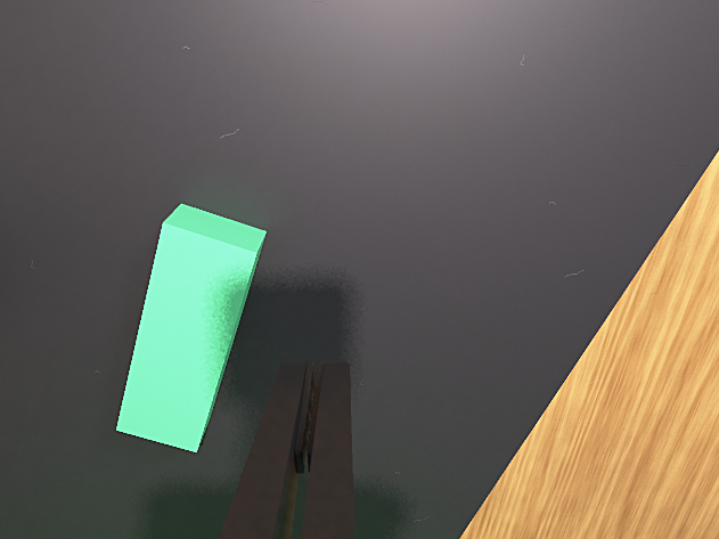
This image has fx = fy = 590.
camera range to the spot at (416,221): 30.7 centimetres
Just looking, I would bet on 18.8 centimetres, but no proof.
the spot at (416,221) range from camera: 30.7 centimetres
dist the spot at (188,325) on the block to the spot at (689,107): 26.7 centimetres
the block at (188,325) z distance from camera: 30 centimetres
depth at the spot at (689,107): 28.2 centimetres
